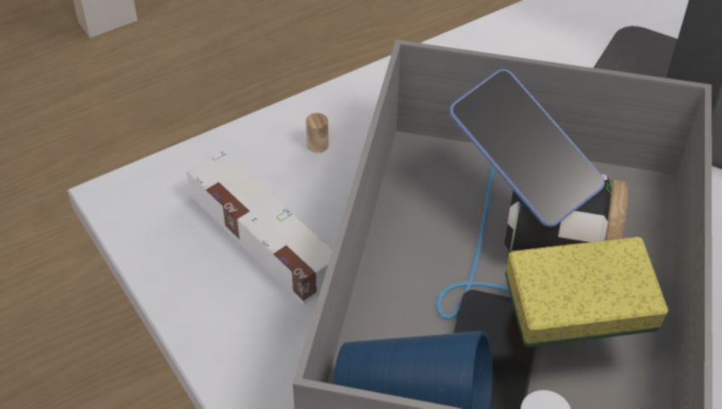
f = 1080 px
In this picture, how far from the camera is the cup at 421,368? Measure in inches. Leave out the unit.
33.1
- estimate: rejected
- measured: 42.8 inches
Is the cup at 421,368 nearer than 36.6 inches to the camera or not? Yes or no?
no
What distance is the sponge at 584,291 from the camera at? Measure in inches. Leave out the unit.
44
